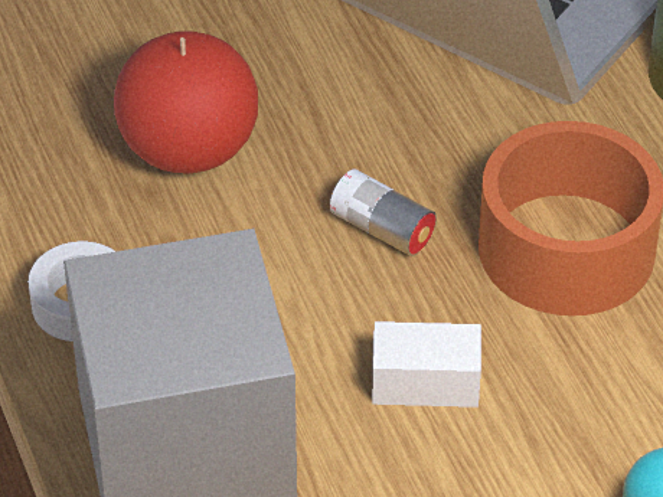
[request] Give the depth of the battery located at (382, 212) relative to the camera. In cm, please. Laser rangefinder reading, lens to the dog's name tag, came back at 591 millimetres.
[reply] The depth is 127cm.
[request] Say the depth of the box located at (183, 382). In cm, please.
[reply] It's about 109.8cm away.
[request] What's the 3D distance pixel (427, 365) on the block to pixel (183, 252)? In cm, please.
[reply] I'd say 13.5cm.
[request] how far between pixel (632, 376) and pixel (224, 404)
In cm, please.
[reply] Estimated: 23.1cm.
